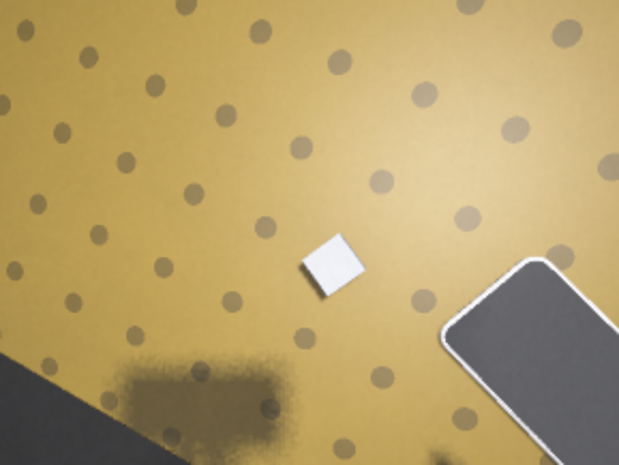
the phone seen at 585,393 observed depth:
30.5cm
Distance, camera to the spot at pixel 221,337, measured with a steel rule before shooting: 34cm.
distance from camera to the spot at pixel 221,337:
34cm
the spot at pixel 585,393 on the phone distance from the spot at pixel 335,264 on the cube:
15.7cm
